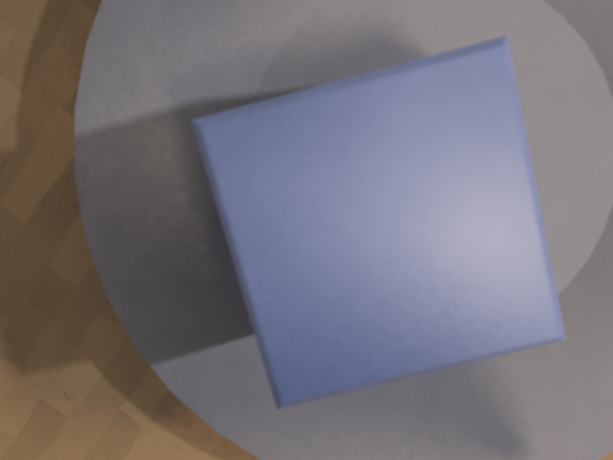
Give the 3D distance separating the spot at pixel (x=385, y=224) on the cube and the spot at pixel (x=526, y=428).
approximately 0.078 meters

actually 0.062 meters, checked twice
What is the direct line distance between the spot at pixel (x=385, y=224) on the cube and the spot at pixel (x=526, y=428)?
0.062 meters

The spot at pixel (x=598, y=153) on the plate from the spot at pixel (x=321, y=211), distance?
approximately 0.063 meters

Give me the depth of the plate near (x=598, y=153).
approximately 0.106 meters

